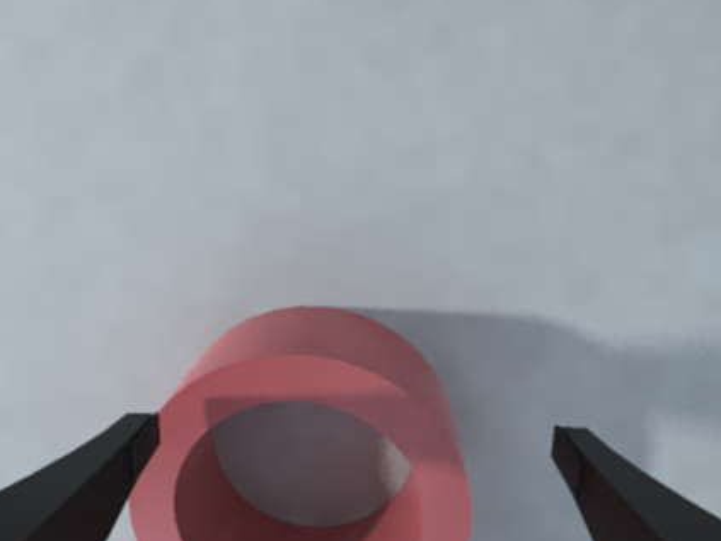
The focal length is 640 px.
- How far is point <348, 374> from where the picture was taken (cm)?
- 17.7 cm
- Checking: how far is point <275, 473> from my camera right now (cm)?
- 23.9 cm
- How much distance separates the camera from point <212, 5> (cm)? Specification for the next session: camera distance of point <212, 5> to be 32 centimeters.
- 20.2 cm
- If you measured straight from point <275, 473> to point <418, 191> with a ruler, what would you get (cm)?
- 11.8 cm
